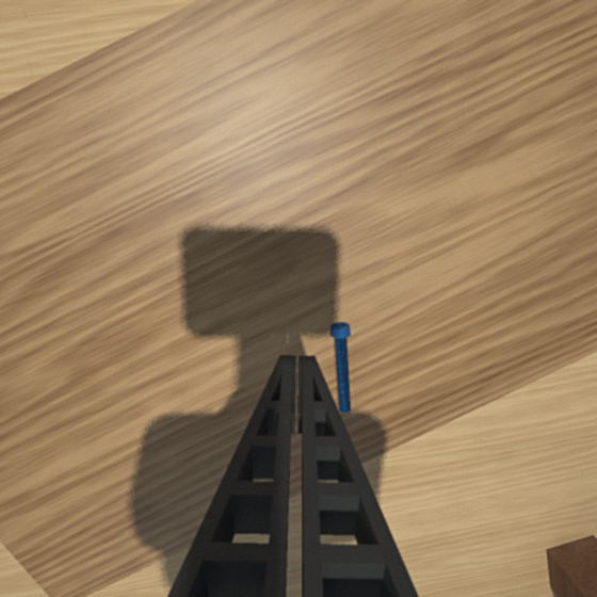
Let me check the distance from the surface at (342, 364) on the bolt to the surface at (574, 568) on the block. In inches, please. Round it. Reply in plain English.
The direct distance between the surface at (342, 364) on the bolt and the surface at (574, 568) on the block works out to 7 in.
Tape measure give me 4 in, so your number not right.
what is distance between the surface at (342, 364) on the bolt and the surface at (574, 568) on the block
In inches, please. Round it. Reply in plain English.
A straight line from the surface at (342, 364) on the bolt to the surface at (574, 568) on the block would be 4 in long.
